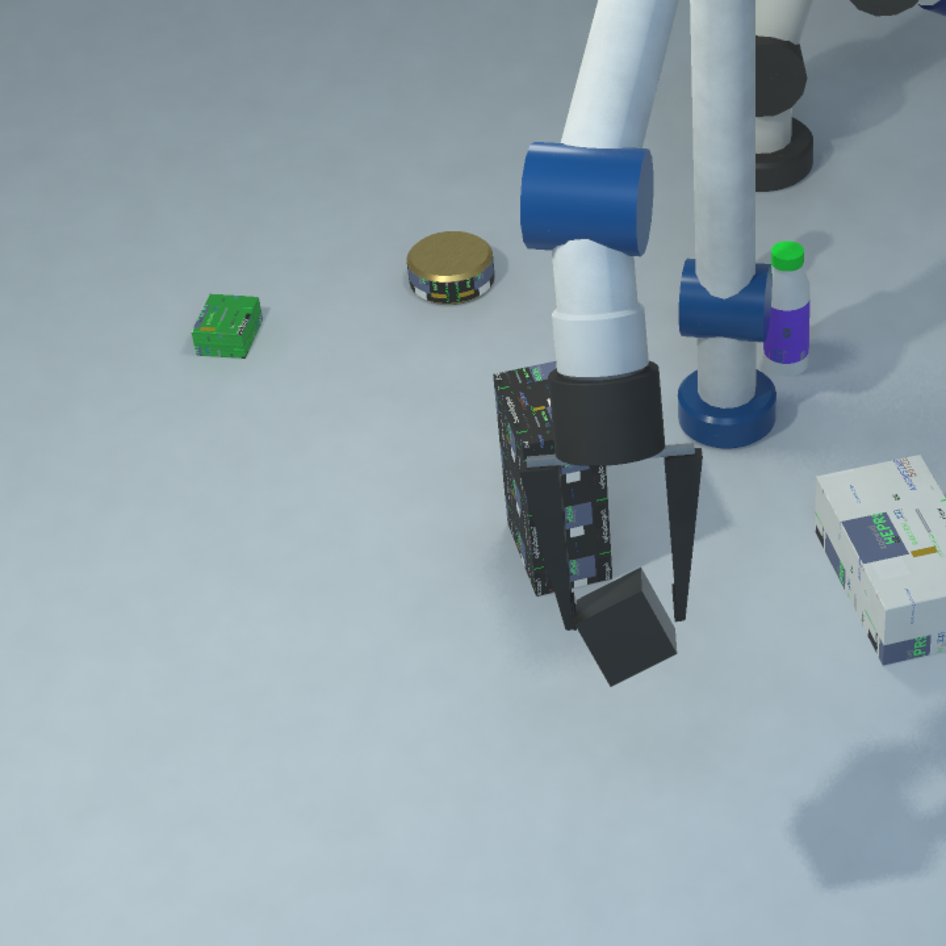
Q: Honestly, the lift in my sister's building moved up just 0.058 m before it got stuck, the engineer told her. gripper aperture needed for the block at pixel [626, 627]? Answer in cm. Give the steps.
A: Depth ≈ 145.8 cm
Endpoints: (588, 647), (662, 608)
Size in pixels = sqrt((662 - 588)^2 + (647 - 608)^2) = 84 px
Focal length ≈ 2190 px
Actual size = depth * size in pixels / focal length = 145.8 * 84 / 2190 = 5.6 cm
